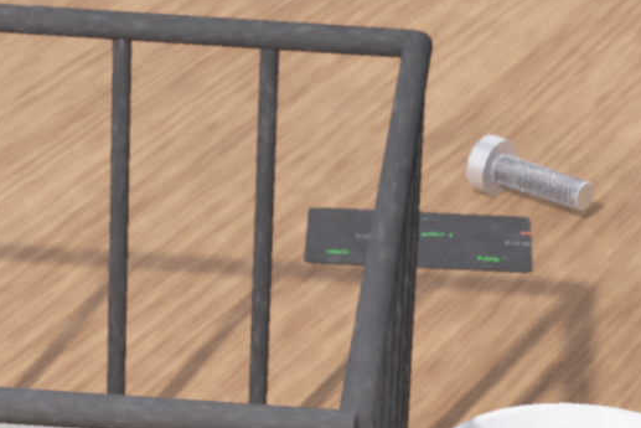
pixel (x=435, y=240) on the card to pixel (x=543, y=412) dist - 35.5cm
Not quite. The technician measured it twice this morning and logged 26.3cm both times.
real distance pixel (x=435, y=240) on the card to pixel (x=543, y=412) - 26.3cm
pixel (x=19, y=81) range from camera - 119cm
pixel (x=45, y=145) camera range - 114.1cm
